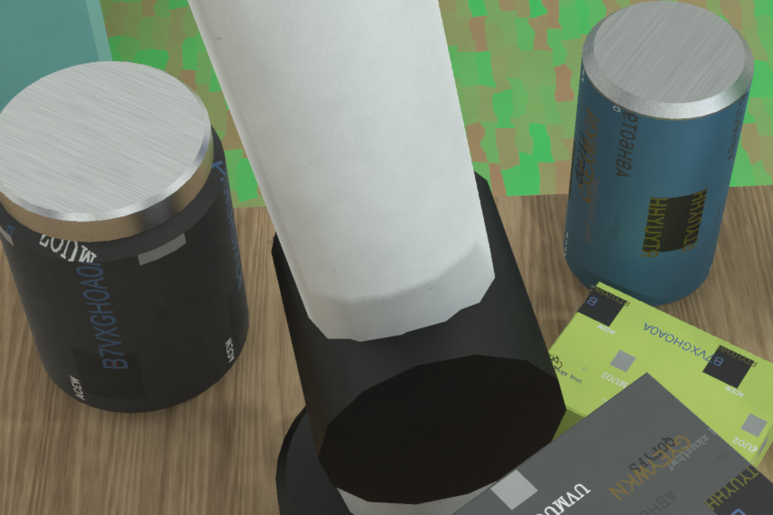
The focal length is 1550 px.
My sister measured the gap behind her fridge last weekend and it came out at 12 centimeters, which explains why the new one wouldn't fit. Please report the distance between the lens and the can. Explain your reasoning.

Real size ≈ 6.4 cm
Edges: (575, 134), (733, 168)
Apparent size = sqrt((733 - 575)^2 + (168 - 134)^2) = 162 px
Distance from the camera = focal length * real size / apparent size = 1550 * 6.4 / 162 = 61.2 cm
